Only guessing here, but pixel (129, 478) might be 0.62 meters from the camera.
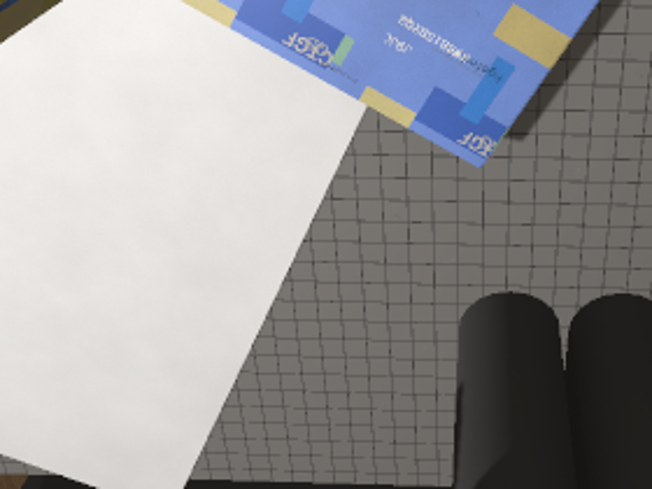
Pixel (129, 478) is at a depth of 0.529 meters.
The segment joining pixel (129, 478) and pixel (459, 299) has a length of 0.222 meters.
